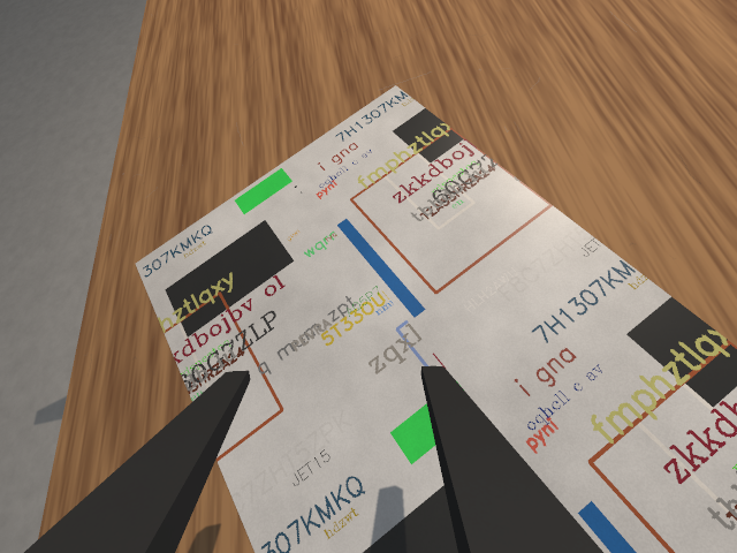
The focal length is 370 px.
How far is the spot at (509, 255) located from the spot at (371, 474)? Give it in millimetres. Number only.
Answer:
122
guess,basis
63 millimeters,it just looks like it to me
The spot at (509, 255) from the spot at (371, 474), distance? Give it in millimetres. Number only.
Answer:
122
